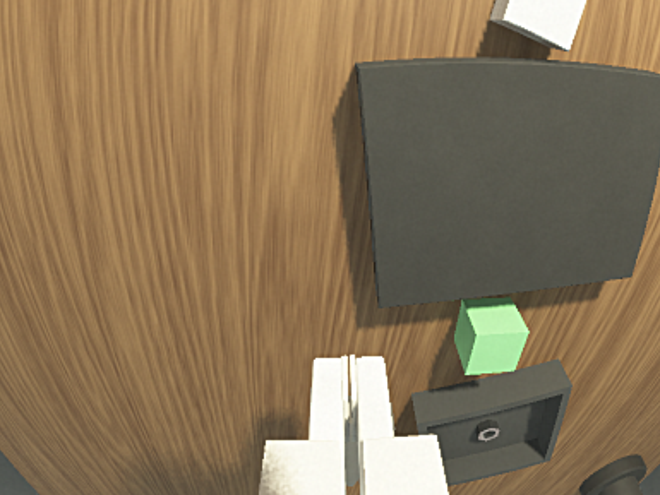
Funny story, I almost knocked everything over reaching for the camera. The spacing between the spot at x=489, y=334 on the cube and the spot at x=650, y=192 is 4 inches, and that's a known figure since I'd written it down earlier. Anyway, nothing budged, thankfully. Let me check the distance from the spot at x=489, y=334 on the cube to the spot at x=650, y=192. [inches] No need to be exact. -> 4
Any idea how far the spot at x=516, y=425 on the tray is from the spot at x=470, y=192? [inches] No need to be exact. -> 8
